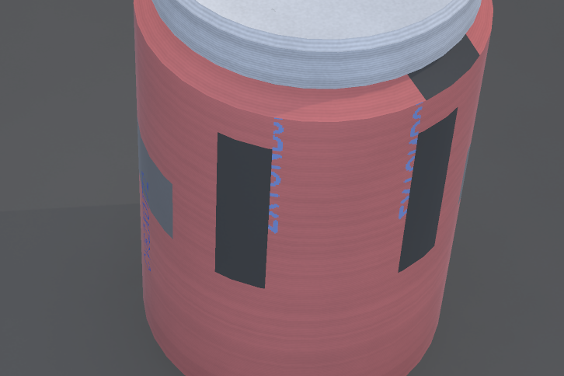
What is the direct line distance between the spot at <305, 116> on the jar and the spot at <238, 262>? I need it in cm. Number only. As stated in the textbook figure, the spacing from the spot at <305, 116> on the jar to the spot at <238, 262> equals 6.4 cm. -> 6.4
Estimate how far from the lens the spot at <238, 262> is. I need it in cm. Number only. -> 45
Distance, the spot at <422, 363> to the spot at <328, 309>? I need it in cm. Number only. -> 7.3
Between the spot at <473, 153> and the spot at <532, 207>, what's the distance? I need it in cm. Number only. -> 3.3
